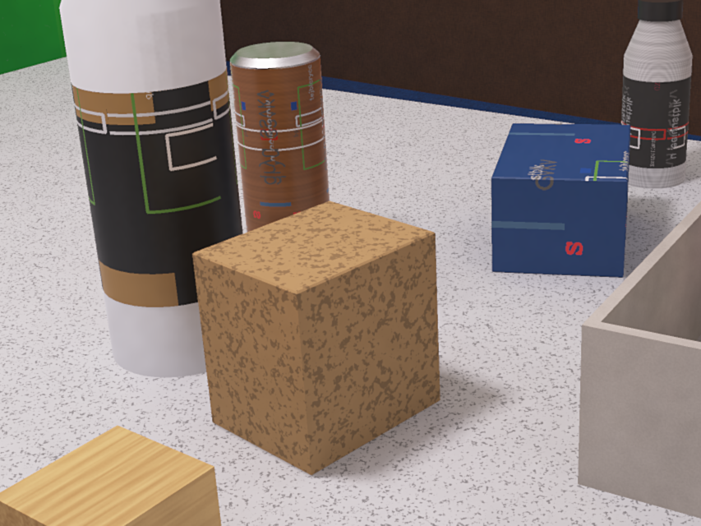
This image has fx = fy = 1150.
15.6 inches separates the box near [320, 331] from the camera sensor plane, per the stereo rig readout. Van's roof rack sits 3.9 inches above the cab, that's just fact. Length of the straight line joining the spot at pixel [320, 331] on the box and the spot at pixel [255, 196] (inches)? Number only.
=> 7.2
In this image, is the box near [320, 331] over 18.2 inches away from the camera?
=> no
